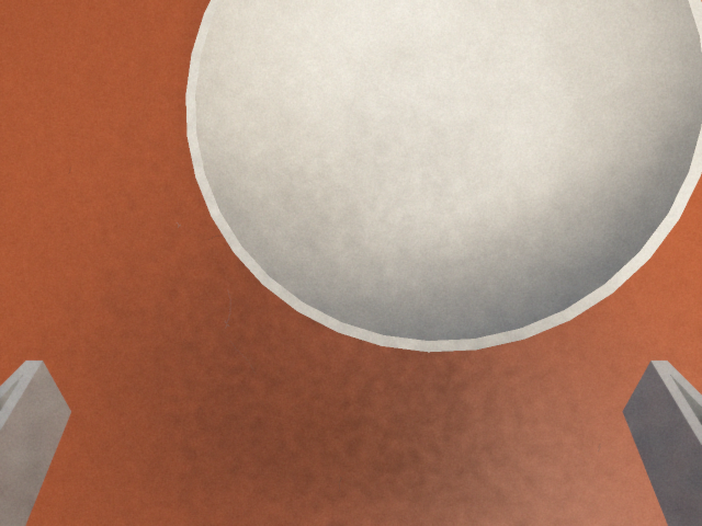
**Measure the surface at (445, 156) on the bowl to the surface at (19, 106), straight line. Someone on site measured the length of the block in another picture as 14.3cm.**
Approximately 17cm

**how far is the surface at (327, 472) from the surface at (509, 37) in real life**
Approximately 16.3cm

